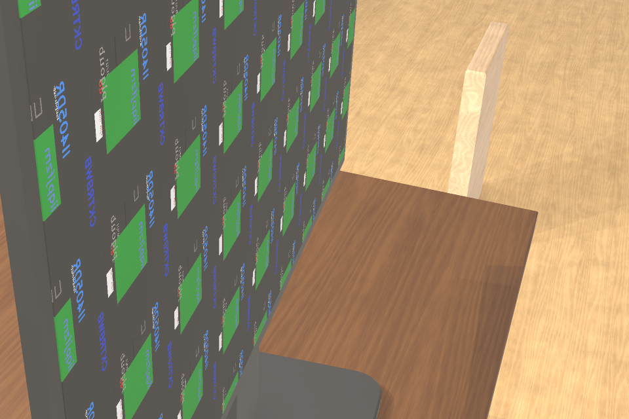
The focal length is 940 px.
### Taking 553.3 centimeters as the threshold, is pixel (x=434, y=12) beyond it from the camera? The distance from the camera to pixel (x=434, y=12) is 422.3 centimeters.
no

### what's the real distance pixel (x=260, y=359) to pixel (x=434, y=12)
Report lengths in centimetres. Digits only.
348.9

